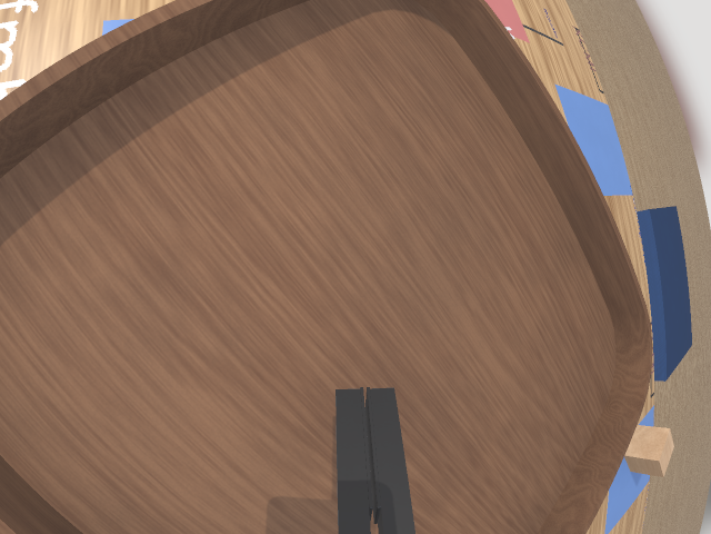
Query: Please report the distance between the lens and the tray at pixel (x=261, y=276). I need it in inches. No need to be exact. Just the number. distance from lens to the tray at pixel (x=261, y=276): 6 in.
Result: 6
